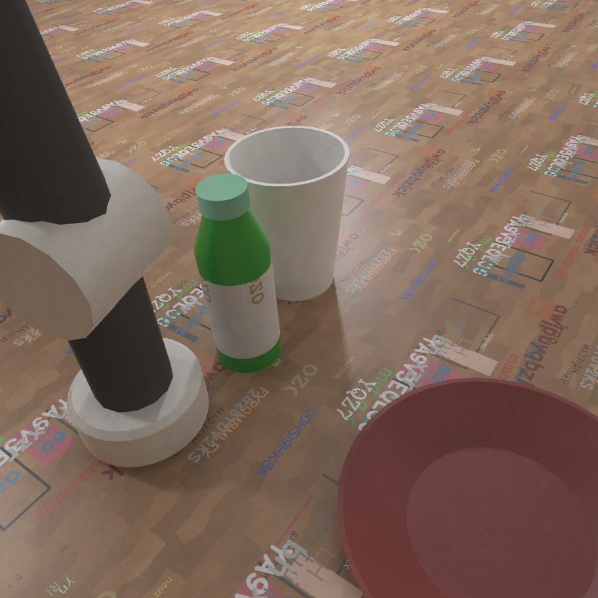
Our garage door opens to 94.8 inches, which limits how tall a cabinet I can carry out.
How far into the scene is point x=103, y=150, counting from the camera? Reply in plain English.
It's about 26.2 inches away.
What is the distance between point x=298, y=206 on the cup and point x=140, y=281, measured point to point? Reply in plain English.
Roughly 5 inches.
